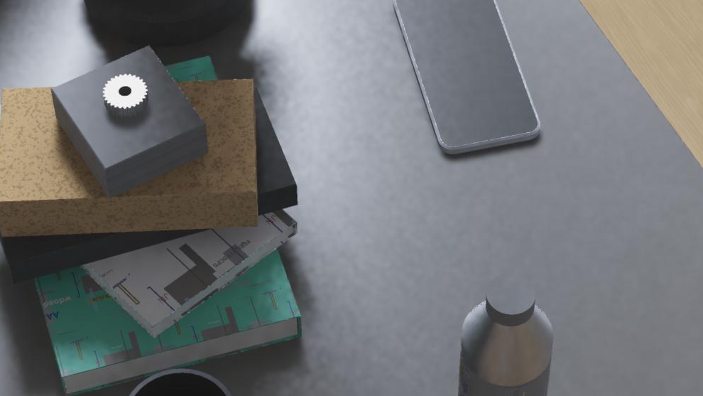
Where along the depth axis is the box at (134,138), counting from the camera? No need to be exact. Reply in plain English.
5 ft or so.

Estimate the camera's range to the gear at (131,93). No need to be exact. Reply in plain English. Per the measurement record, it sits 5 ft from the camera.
The depth is 5 ft.

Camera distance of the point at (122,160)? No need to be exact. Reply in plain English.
5 ft.

